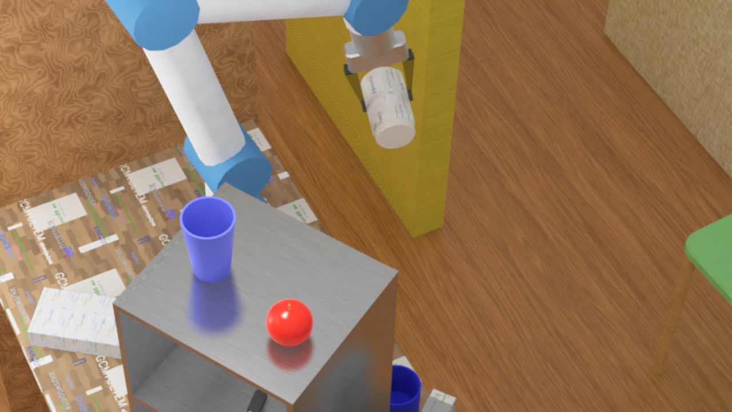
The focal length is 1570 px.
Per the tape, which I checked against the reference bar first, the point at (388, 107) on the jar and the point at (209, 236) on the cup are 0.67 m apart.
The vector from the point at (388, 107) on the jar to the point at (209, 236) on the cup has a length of 0.67 m.
